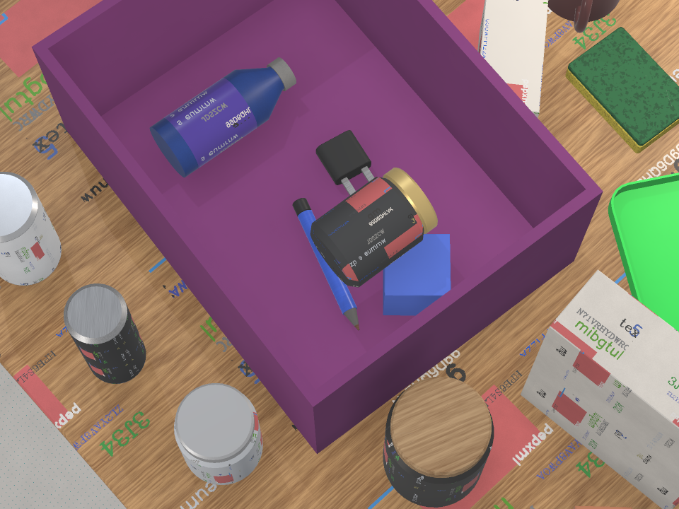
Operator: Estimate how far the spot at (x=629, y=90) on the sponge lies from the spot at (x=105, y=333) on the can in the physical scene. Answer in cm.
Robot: Around 55 centimetres, point to point.
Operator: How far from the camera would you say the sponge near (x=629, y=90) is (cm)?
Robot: It's about 144 centimetres away.
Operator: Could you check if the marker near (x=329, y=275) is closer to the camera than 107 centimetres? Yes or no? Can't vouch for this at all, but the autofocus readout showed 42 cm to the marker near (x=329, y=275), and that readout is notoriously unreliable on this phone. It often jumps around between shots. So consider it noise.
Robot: no
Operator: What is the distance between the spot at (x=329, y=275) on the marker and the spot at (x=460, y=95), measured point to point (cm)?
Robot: Just about 20 centimetres.
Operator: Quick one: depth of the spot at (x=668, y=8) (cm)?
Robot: Close to 150 centimetres.
